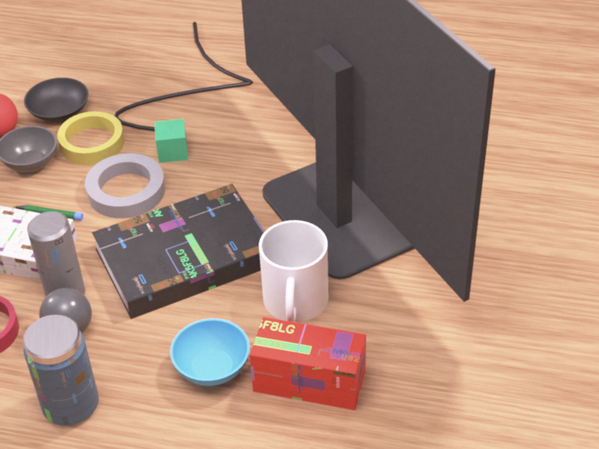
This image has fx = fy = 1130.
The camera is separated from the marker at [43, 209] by 1.6 meters.
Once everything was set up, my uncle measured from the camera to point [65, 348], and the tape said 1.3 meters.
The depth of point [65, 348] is 1.3 meters.
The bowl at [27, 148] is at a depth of 1.8 meters.
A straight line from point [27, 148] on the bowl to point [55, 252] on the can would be 0.4 meters long.
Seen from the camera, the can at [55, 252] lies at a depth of 1.4 meters.
